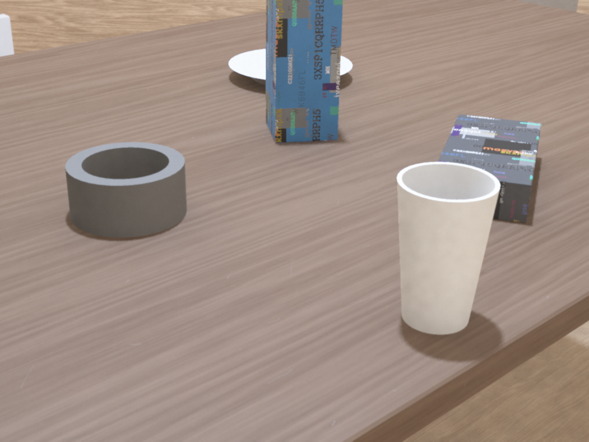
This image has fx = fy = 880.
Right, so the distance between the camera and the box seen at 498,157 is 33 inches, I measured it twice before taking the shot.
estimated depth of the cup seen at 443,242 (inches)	23.2
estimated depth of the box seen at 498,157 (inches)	33
